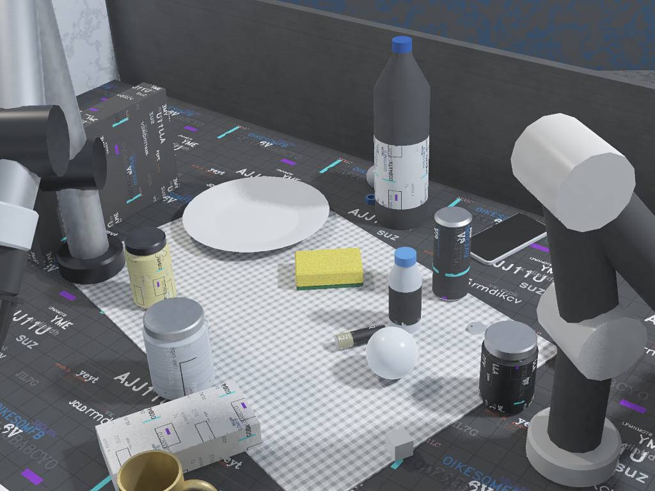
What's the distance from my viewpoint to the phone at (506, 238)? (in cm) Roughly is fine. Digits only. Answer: 146
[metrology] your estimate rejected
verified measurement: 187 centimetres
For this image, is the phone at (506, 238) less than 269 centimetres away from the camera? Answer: yes
